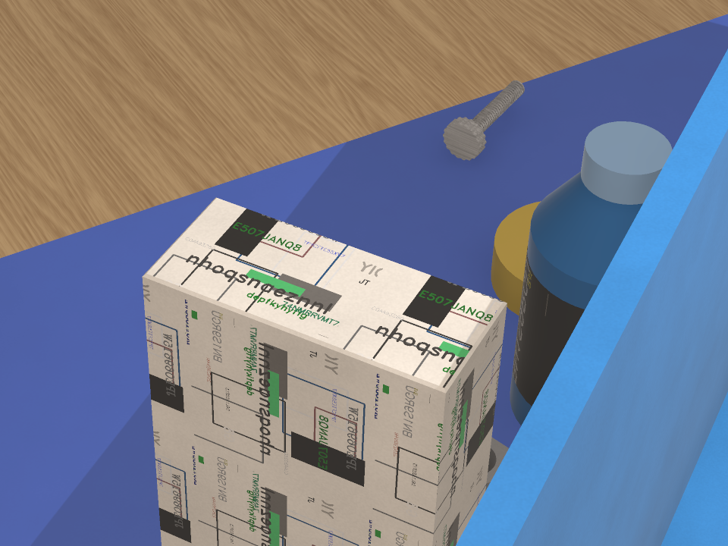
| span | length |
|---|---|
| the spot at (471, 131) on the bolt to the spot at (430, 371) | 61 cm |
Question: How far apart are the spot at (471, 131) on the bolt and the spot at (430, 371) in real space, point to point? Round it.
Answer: 61 cm

